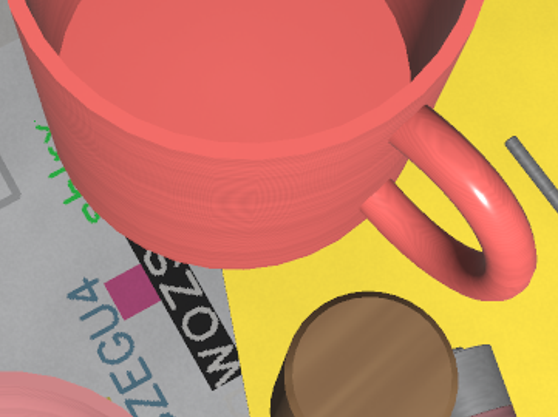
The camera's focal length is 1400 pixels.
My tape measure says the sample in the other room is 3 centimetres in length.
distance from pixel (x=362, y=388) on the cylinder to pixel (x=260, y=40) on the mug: 11 centimetres
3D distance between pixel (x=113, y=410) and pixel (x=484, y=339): 9 centimetres
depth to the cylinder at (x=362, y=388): 26 centimetres
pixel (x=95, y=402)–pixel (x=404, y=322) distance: 7 centimetres
